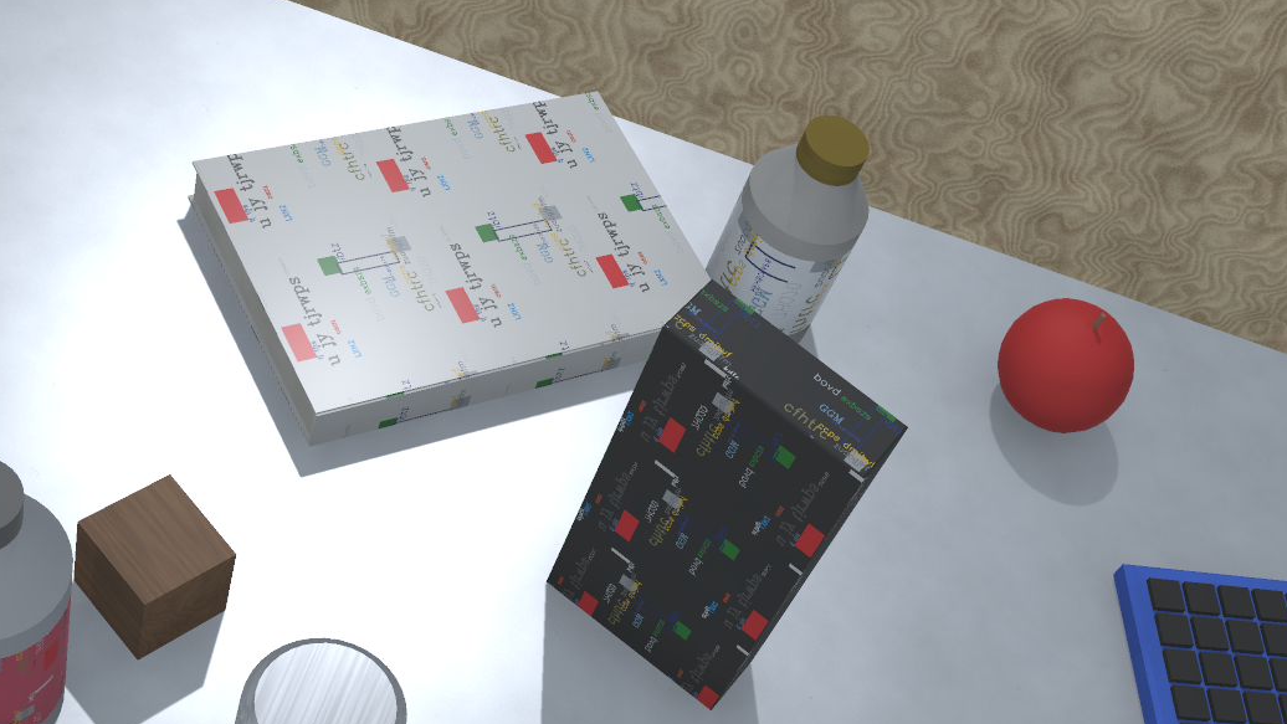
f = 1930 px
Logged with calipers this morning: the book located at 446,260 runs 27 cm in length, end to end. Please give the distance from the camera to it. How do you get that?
Real size ~ 27.0 cm (your figure)
Endpoints: (241, 306), (661, 198)
Size in pixels = sqrt((661 - 241)**2 + (306 - 198)**2) = 434 px
Depth = focal length * real size / size in pixels = 1930 * 27.0 / 434 = 120.1 cm
